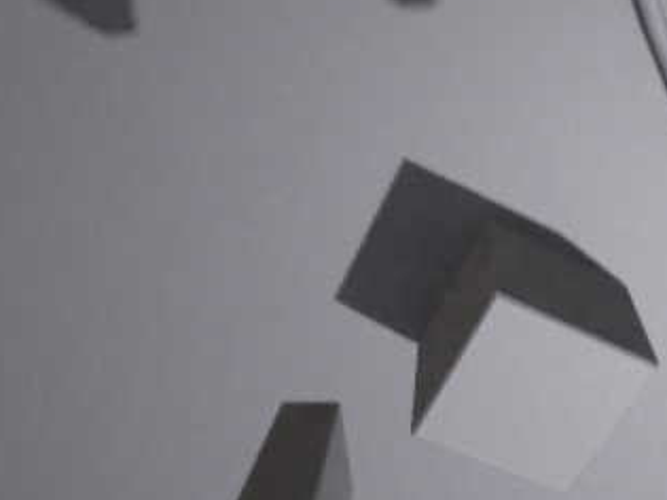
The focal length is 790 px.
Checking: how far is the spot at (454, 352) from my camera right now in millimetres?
roughly 194mm

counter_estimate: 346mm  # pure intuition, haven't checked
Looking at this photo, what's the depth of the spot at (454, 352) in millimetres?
roughly 194mm

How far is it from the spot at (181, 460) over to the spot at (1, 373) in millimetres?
roughly 73mm

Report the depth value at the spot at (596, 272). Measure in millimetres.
roughly 222mm

